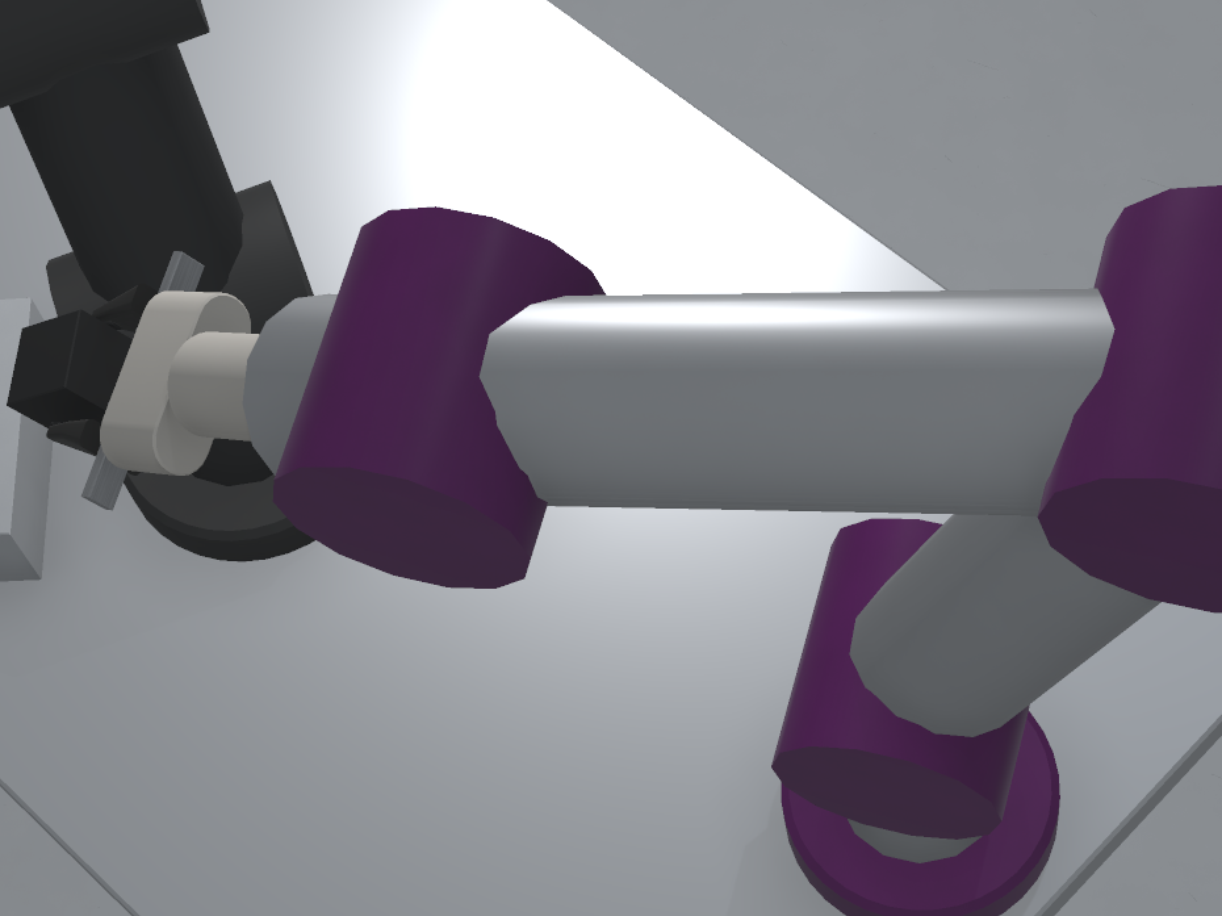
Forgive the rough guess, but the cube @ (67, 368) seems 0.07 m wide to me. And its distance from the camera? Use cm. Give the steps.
Physical size ≈ 4.6 cm
Edge pixels: (18, 351), (114, 387)
Apparent size = √((114 − 18)² + (387 − 351)²) = 103 px
Focal length ≈ 3020 px
Depth = focal length × physical size / apparent size = 3020 × 4.6 / 103 = 134.9 cm
